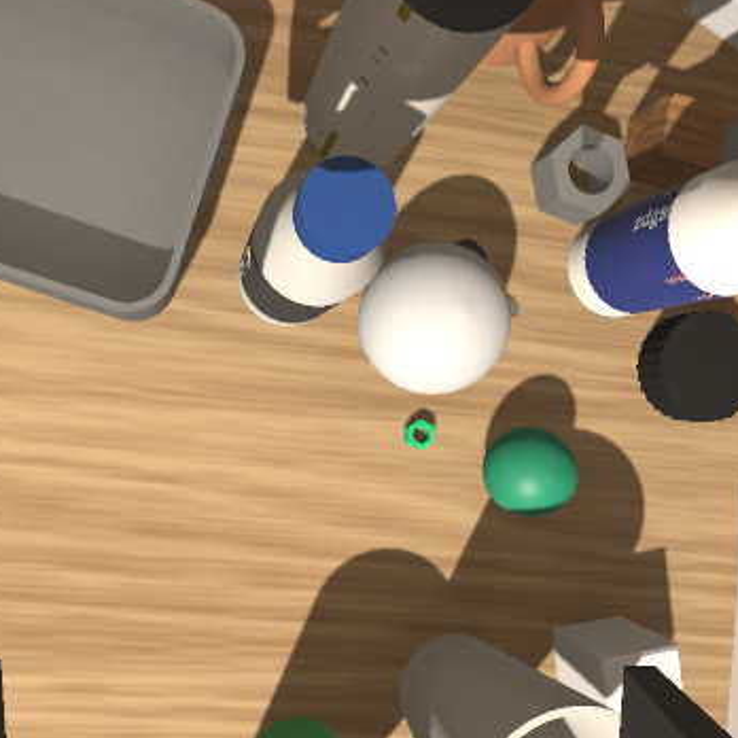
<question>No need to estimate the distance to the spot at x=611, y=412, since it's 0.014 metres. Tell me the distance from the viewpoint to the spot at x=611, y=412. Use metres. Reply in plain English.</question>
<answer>That 0.014 metres doesn't fit this picture. I'd estimate 0.366 metres.</answer>
